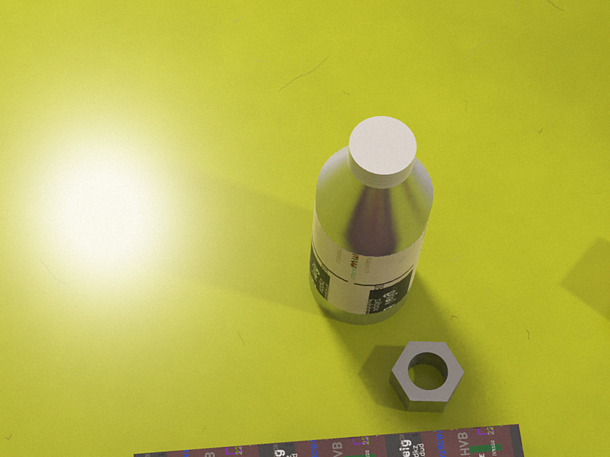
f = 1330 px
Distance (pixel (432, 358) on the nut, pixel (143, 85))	232 millimeters.
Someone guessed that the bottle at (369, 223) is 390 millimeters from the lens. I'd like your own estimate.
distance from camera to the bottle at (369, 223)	607 millimeters.
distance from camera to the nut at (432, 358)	683 millimeters.
